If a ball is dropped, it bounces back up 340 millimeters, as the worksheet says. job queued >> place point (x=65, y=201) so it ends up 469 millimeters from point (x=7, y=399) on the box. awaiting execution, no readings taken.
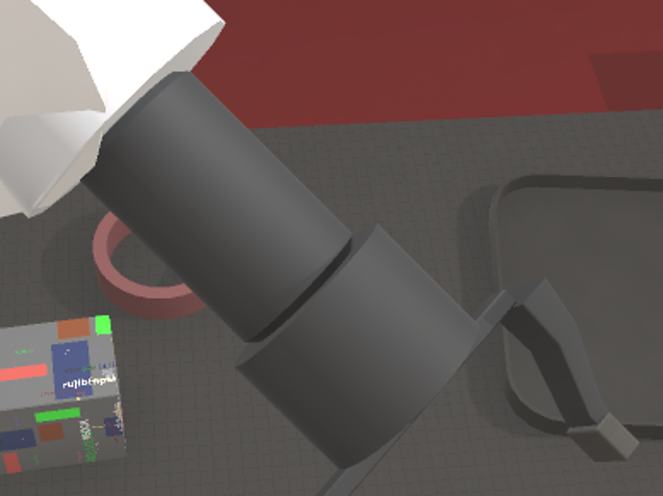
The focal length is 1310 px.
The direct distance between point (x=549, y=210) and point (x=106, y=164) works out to 625 millimeters.
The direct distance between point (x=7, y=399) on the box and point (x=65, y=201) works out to 227 millimeters.
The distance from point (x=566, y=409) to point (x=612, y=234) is 544 millimeters.
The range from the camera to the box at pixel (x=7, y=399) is 752 millimeters.
